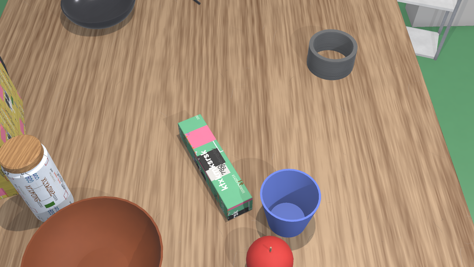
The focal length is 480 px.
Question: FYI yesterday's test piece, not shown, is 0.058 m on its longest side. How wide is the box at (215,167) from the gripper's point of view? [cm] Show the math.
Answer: Distance from the camera: about 77.5 cm
Endpoints: (201, 173), (227, 158)
Size in the image = sqrt((227 - 201)^2 + (173 - 158)^2) = 30 px
Real size = distance from the camera * size in the image / focal length = 77.5 * 30 / 480 = 4.8 cm
